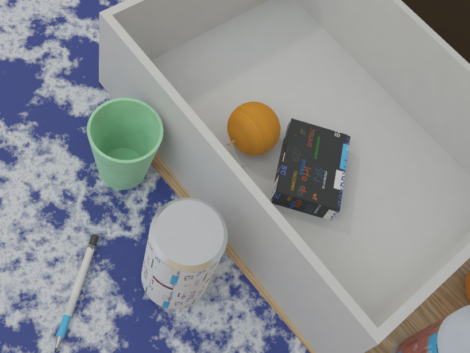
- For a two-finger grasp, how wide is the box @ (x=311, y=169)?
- 7.3 cm.
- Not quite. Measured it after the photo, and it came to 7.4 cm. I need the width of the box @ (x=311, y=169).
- 7.4 cm.
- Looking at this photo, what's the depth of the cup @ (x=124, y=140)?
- 68.4 cm.
